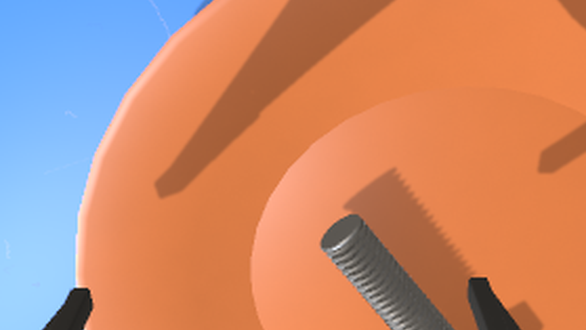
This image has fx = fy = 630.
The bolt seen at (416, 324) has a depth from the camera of 19.6 centimeters.
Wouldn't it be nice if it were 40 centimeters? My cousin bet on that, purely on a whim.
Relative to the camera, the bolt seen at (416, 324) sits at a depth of 19.6 centimeters.
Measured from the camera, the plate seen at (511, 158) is 19 centimeters away.
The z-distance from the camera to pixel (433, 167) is 19.4 centimeters.
